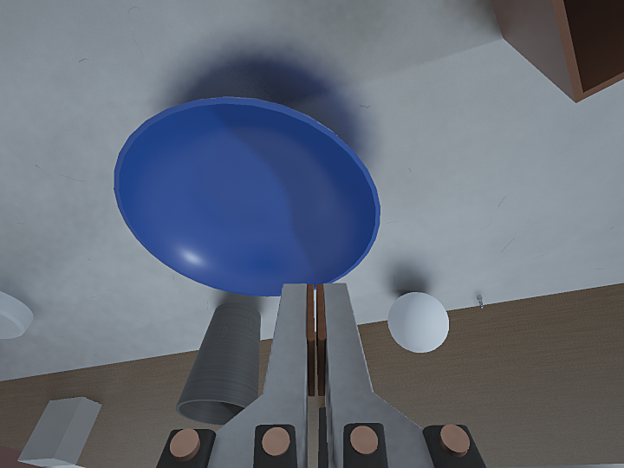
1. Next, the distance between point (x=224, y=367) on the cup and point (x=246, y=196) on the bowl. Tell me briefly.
16.4 cm
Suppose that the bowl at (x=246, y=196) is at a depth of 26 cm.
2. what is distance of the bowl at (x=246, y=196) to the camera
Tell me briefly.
That's given as 26 cm.
